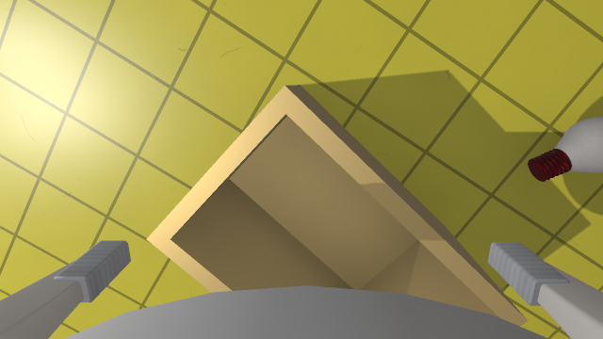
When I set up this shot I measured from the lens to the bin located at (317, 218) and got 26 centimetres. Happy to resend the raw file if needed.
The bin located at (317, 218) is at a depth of 26 centimetres.
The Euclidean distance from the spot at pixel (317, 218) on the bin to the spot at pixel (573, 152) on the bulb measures 17.9 centimetres.
